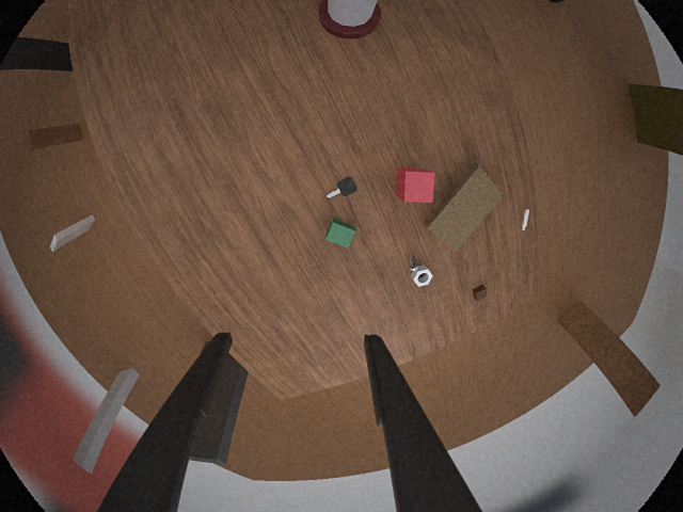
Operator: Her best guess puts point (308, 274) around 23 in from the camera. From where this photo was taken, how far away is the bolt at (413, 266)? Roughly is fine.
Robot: In camera coordinates, the bolt at (413, 266) has a depth of 16 in.
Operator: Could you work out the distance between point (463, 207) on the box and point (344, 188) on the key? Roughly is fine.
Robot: As the crow flies, point (463, 207) on the box to point (344, 188) on the key is 8 in.
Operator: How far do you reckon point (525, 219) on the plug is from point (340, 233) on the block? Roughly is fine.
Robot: As the crow flies, point (525, 219) on the plug to point (340, 233) on the block is 14 in.
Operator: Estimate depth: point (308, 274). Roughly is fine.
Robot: Measured from the camera, point (308, 274) is 16 in away.
